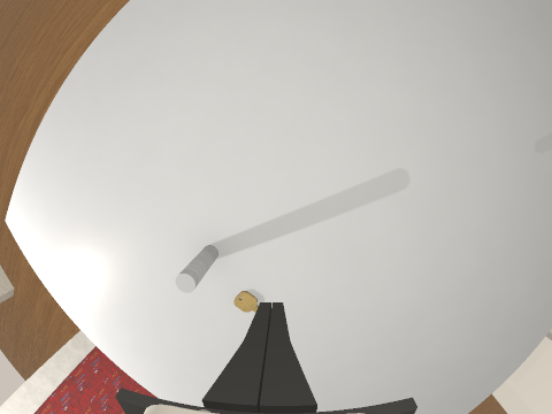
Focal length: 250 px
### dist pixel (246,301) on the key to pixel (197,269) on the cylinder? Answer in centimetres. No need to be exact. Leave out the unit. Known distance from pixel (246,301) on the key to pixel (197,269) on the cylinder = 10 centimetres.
10

